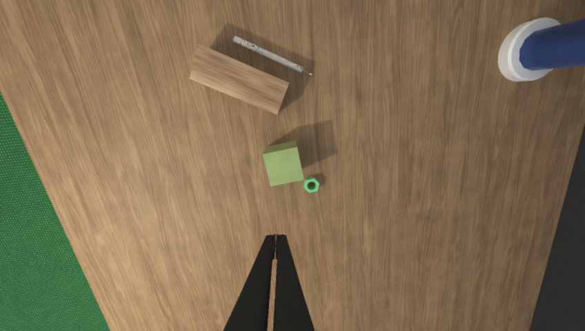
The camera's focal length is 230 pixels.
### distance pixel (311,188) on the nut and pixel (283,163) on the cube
~3.7 inches

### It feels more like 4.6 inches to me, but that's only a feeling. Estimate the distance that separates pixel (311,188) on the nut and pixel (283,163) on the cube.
~3.7 inches

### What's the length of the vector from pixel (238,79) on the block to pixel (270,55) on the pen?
~2.7 inches

